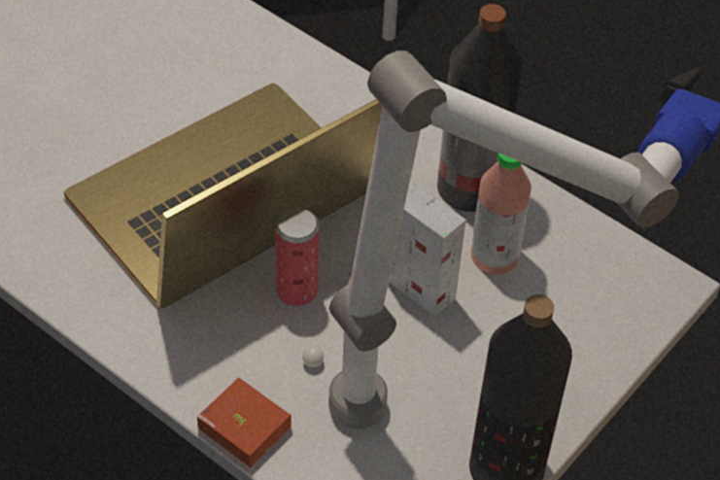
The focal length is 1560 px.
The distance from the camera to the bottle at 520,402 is 1.6 metres.
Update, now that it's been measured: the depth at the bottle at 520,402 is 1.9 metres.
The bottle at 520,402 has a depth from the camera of 1.9 metres.
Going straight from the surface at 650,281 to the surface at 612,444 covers 1 metre.
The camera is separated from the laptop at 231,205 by 2.1 metres.
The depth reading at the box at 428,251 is 2.2 metres.
